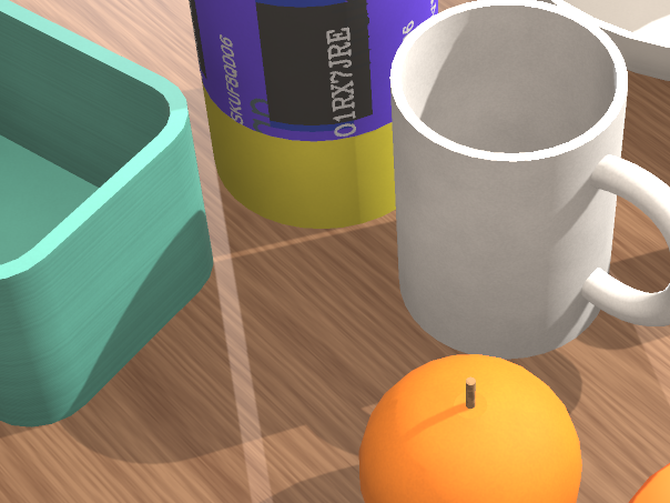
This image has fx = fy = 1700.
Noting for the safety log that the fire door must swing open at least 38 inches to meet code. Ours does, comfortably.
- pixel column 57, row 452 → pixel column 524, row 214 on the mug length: 6 inches
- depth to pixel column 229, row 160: 22 inches
